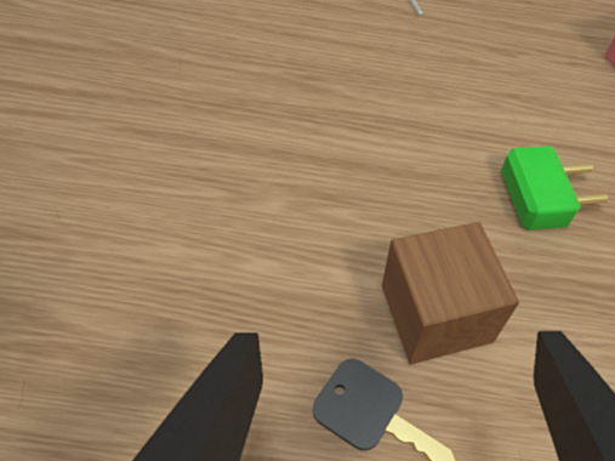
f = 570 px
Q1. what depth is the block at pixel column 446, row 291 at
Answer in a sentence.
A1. The range from the camera to the block at pixel column 446, row 291 is 20.1 centimeters.

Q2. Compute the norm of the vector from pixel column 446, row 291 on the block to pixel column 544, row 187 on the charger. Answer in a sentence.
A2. The direct distance between pixel column 446, row 291 on the block and pixel column 544, row 187 on the charger works out to 9 centimeters.

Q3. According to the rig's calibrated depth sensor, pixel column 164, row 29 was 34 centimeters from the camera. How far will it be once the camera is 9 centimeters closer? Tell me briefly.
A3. It works out to 25 centimeters.

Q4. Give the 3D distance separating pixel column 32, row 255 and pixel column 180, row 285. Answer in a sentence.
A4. Pixel column 32, row 255 and pixel column 180, row 285 are 6.3 centimeters apart.

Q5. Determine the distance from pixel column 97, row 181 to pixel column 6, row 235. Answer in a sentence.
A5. Going straight from pixel column 97, row 181 to pixel column 6, row 235 covers 4.3 centimeters.

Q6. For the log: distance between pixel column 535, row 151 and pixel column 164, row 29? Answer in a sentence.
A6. The vector from pixel column 535, row 151 to pixel column 164, row 29 has a length of 21.7 centimeters.

